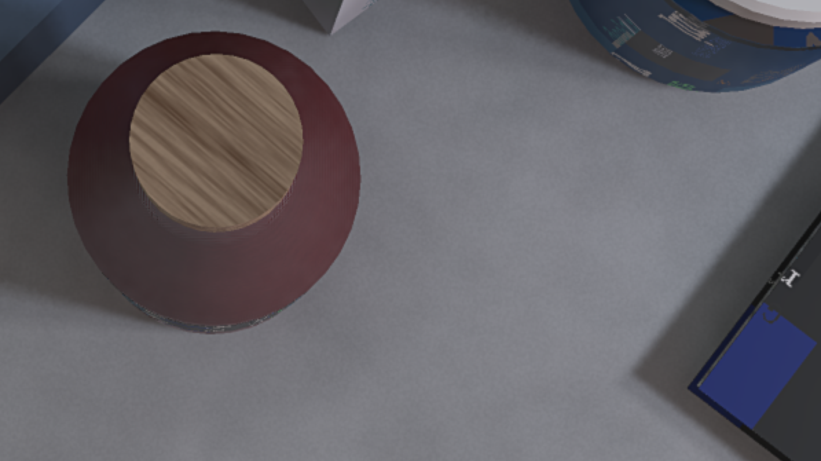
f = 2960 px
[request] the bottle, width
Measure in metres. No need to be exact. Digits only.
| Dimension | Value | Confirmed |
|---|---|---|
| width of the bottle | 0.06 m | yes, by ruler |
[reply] 0.06
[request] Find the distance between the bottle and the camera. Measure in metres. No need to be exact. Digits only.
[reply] 0.52
